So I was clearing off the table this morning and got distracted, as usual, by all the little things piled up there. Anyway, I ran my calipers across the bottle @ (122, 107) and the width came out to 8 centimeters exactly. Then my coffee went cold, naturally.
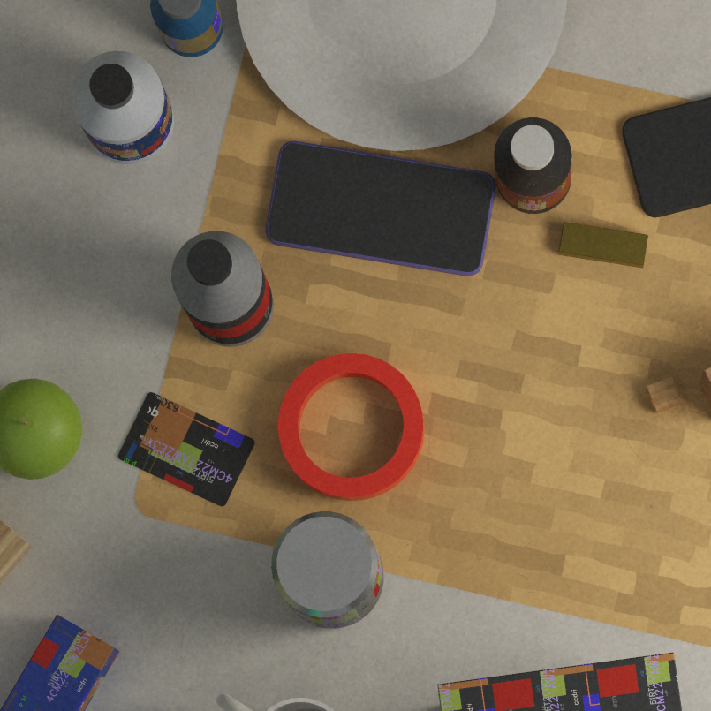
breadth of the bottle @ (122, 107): 8 centimeters
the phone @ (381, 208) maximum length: 20 centimeters
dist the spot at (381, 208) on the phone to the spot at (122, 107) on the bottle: 27 centimeters
